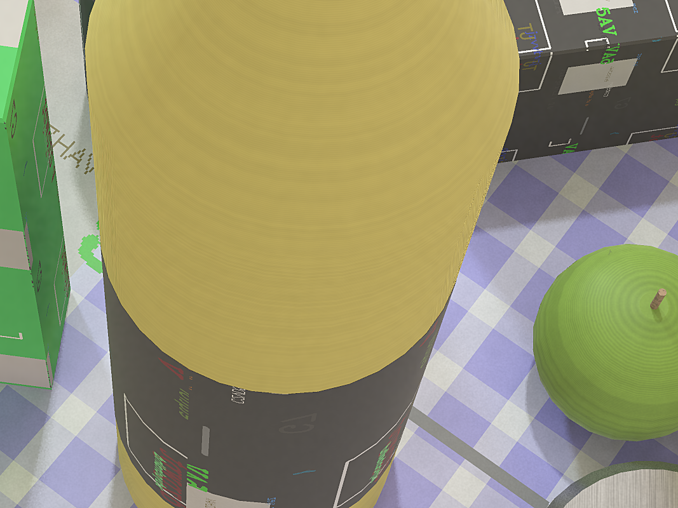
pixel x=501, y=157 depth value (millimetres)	611
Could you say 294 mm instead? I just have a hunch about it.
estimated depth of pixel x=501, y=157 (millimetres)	611
